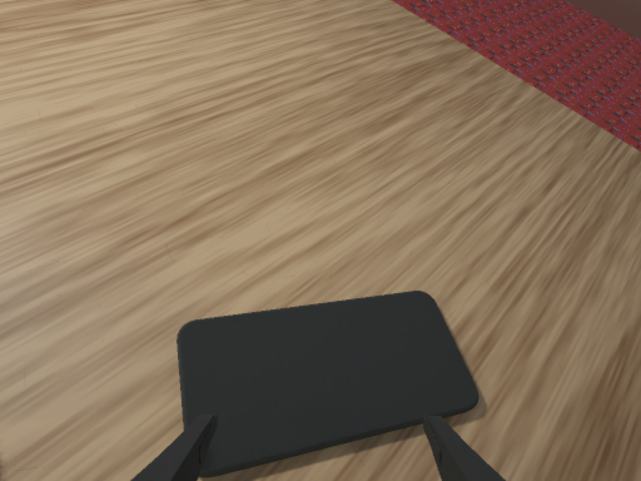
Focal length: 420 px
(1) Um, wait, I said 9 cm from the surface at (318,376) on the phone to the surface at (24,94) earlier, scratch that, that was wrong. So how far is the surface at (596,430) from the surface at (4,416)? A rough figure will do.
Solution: approx 31 cm
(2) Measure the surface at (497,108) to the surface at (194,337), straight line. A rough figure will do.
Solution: approx 41 cm
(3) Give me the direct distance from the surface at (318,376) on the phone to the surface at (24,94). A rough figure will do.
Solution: About 30 cm.
